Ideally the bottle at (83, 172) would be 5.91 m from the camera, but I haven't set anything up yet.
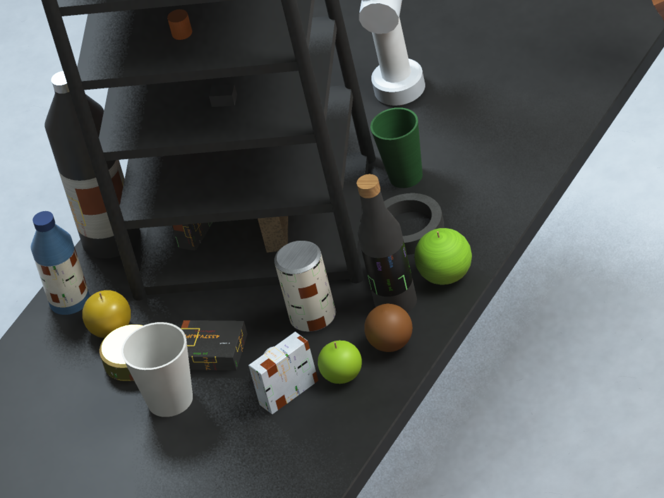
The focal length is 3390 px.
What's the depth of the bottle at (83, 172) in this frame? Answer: 4.85 m
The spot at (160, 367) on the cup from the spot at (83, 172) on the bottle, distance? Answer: 0.38 m
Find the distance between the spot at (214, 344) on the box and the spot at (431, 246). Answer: 0.33 m
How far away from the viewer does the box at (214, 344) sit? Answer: 4.75 m
